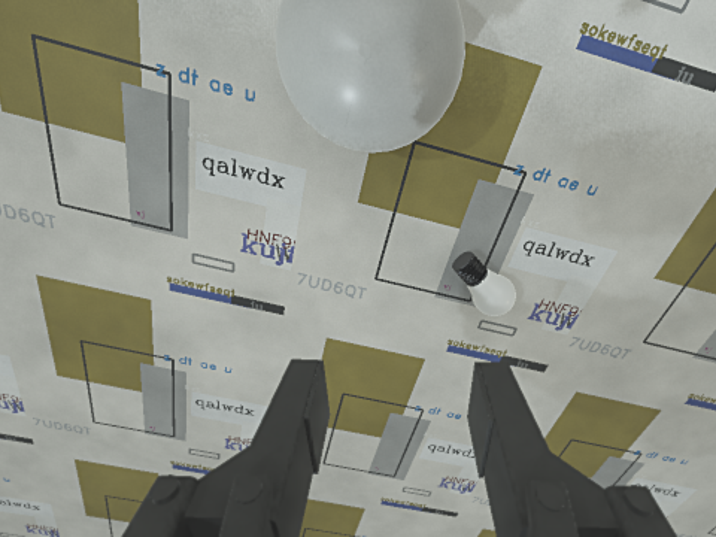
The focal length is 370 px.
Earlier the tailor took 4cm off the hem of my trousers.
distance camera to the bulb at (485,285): 19cm.
